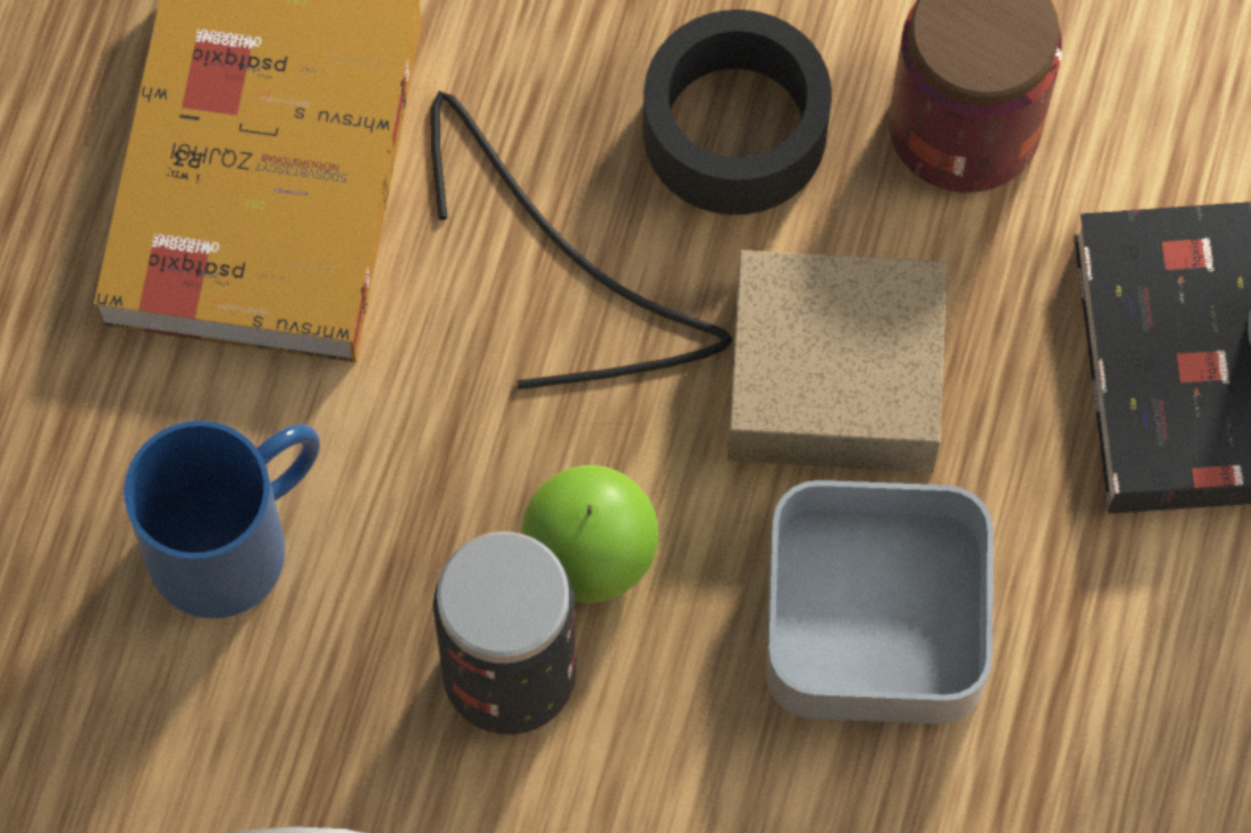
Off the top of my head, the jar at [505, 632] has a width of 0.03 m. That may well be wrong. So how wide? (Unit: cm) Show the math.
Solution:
Distance ≈ 192.3 cm
Endpoints: (438, 642), (575, 623)
Size in pixels = √((575 - 438)² + (642 - 623)²) = 138 px
Focal length ≈ 3840 px
Physical size = distance × size in pixels / focal length = 192.3 × 138 / 3840 = 6.9 cm
